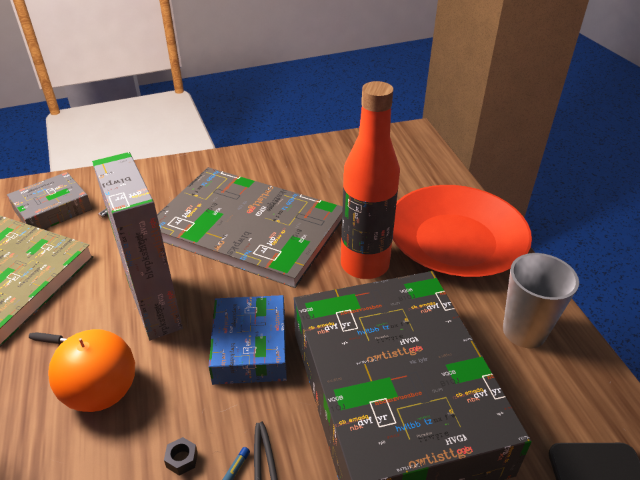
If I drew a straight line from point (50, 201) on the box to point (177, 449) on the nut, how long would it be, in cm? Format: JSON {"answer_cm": 40.4}
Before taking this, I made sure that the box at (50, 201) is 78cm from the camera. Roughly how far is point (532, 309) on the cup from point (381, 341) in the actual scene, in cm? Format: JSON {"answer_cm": 15.6}
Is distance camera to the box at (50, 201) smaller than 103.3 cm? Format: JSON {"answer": true}
